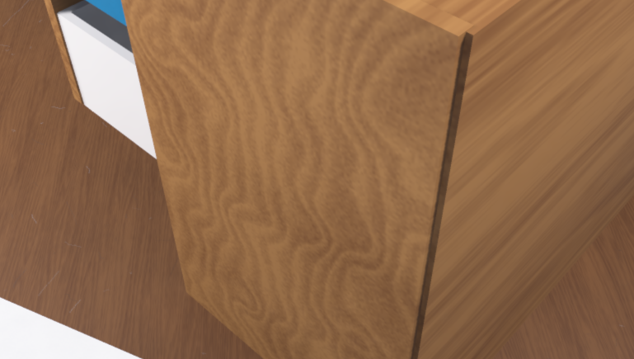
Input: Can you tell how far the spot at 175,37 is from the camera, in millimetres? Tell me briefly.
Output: Approximately 454 mm.
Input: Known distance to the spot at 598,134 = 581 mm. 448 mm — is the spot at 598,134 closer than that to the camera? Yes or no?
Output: no
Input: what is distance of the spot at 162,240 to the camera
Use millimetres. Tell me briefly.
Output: 817 mm.
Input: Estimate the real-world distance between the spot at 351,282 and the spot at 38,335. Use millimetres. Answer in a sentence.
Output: It comes to 201 mm.
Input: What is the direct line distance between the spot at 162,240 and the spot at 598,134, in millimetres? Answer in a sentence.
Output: It comes to 468 mm.
